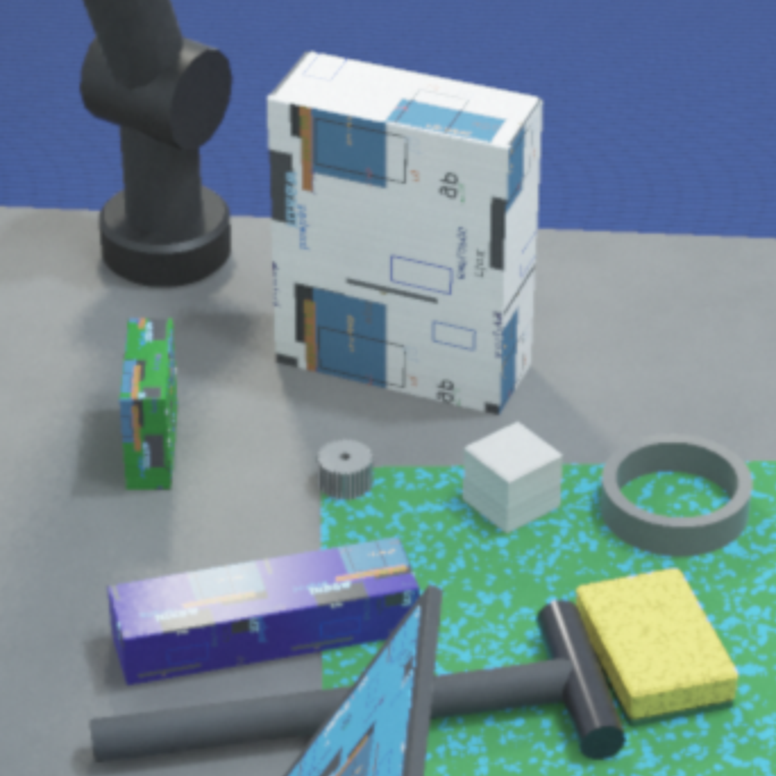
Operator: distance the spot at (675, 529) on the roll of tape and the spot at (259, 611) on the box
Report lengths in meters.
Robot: 0.27m
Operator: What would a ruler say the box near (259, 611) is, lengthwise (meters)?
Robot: 0.18m
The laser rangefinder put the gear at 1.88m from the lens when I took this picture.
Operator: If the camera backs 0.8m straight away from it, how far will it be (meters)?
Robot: 2.68m
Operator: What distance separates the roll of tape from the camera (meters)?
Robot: 1.83m
